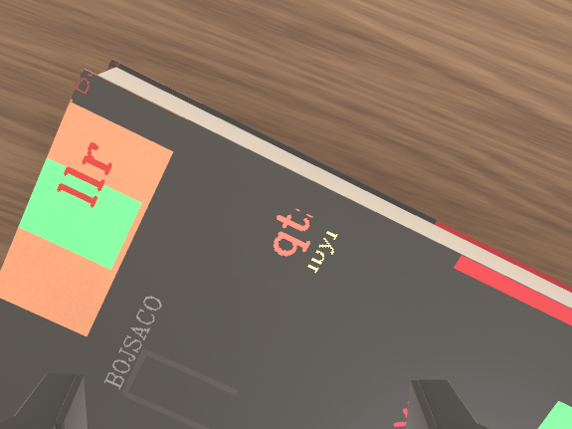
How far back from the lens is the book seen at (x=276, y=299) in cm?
Looks like 17.4 cm.
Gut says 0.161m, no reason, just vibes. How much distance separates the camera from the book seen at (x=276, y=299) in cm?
It's roughly 17.4 cm from the lens.
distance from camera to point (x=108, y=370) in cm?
Its depth is about 18 cm.
